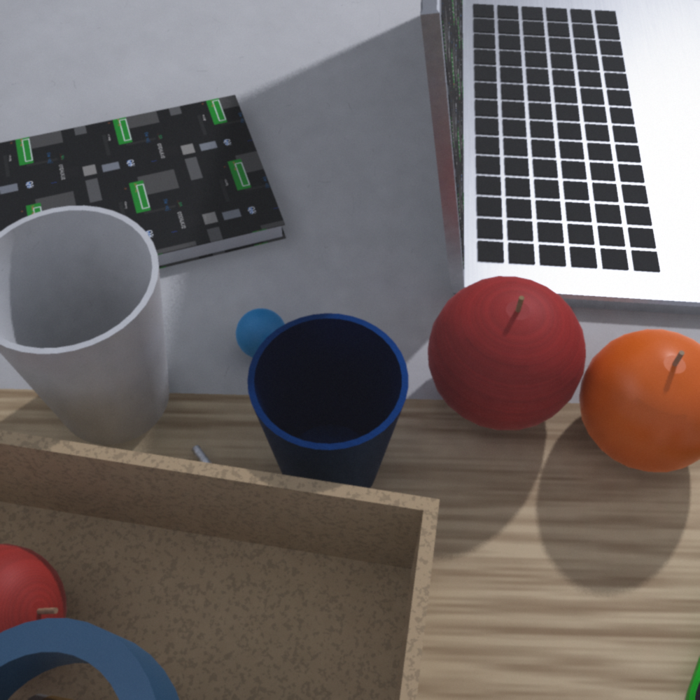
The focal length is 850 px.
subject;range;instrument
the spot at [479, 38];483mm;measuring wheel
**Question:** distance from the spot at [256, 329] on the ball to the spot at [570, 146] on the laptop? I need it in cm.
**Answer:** 19.6 cm.

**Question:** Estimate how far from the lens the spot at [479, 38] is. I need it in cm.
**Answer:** 48.3 cm.

